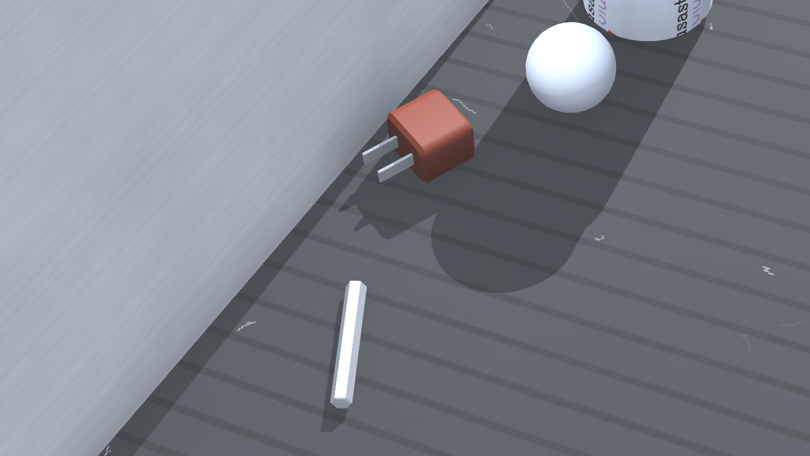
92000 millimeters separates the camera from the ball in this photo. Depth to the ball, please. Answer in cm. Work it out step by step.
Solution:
92000 millimeters can't be right, so I'll go by the picture.
Real size ≈ 3.9 cm
Edge pixels: (538, 99), (603, 35)
Size in pixels = √((603 − 538)² + (99 − 35)²) = 91 px
Focal length ≈ 1630 px
Depth = focal length × real size ÷ size in pixels = 1630 × 3.9 ÷ 91 = 69.9 cm
